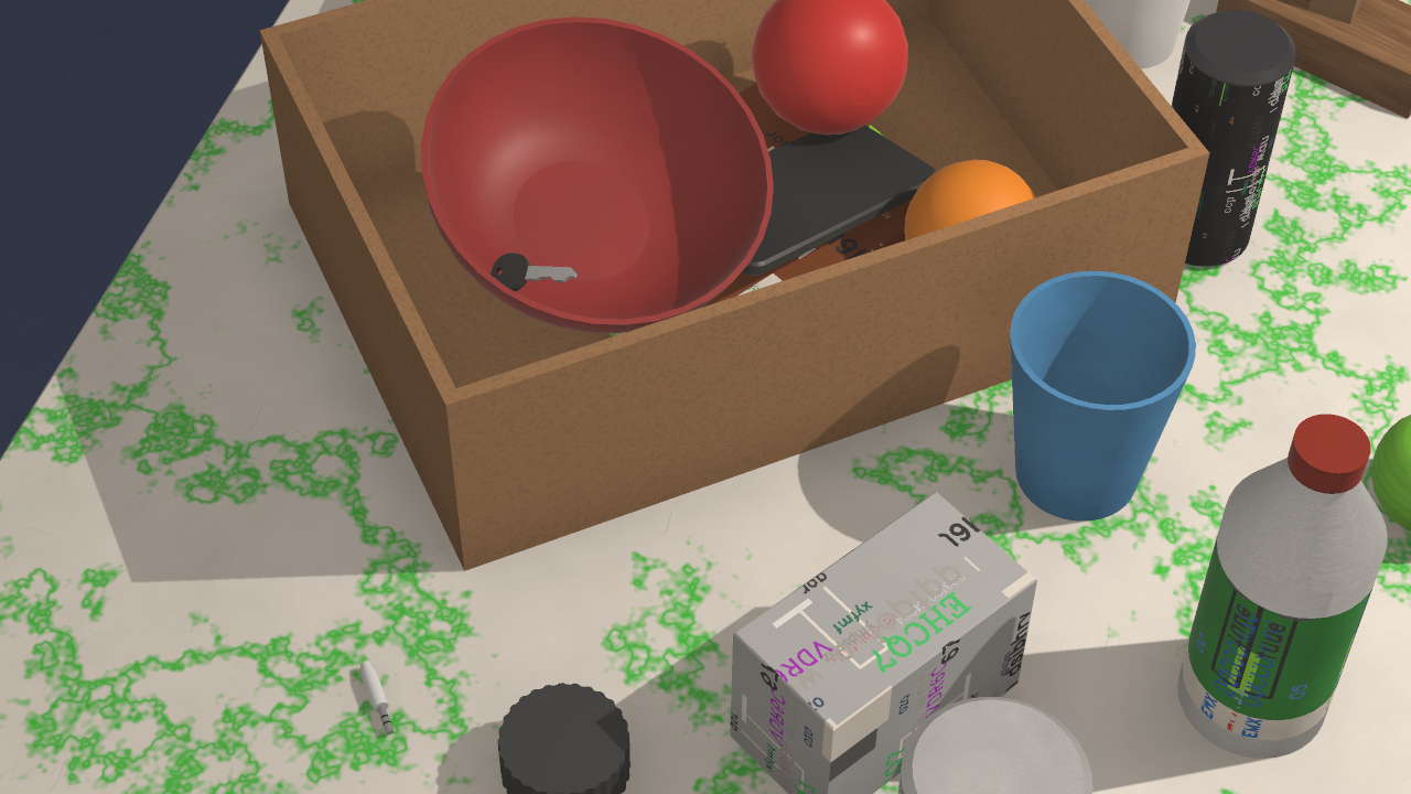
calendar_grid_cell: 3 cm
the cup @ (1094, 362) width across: 7.6 cm
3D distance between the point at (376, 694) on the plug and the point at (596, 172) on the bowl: 28.8 cm
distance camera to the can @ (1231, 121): 120.1 cm
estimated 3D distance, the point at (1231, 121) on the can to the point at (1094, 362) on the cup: 13.6 cm
